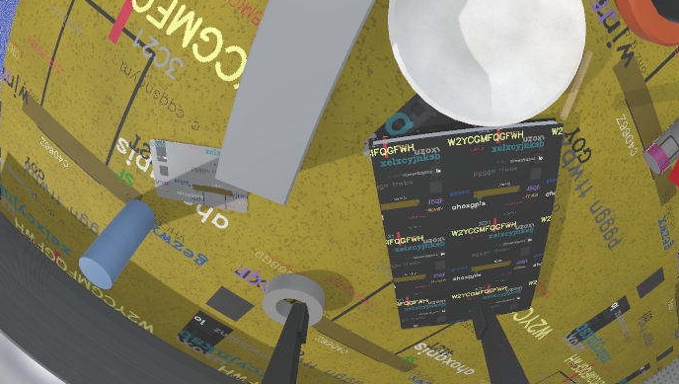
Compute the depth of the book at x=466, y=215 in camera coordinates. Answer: Approx. 234mm.
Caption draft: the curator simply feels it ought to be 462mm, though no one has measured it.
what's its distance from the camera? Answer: Approx. 234mm.
